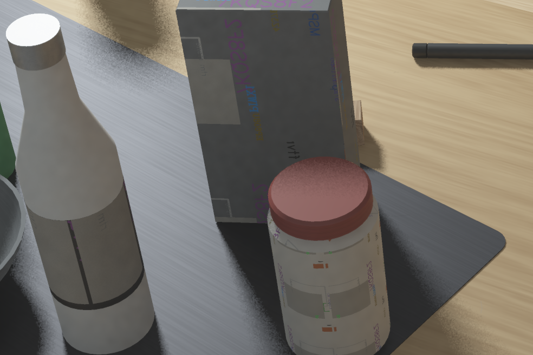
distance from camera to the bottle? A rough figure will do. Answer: 98 cm
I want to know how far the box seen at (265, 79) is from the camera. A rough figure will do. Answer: 106 cm
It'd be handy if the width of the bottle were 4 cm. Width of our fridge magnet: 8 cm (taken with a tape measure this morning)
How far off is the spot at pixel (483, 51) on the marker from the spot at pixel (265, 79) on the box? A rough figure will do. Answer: 25 cm
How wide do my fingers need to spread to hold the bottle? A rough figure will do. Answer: 6 cm
